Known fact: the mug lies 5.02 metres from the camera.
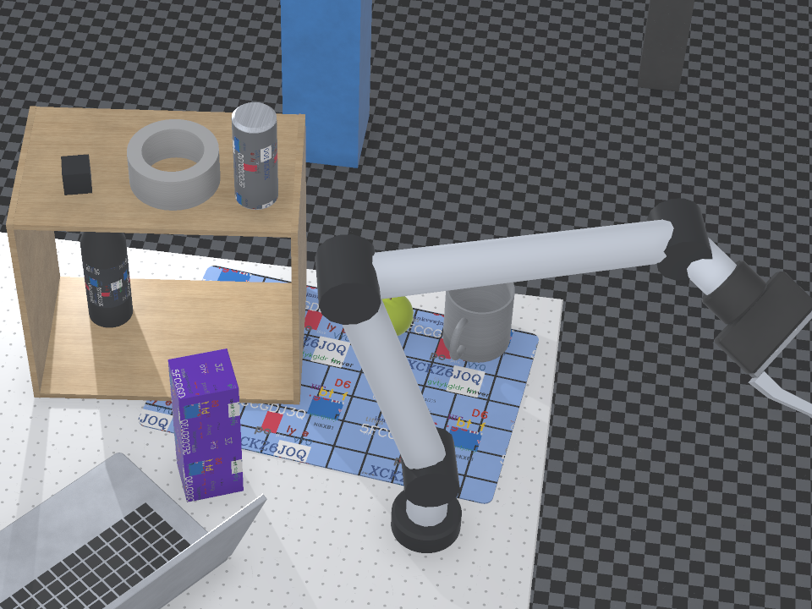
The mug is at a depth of 5.02 metres.
